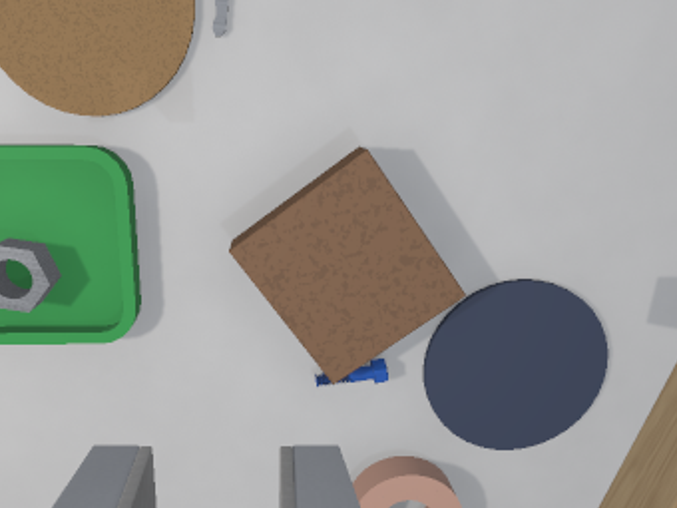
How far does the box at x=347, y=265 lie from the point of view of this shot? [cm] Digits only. 27.7
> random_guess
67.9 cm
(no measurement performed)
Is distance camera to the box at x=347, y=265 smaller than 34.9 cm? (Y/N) Y
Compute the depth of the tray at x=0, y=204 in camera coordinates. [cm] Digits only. 27.3
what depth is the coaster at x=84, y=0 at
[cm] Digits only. 25.7
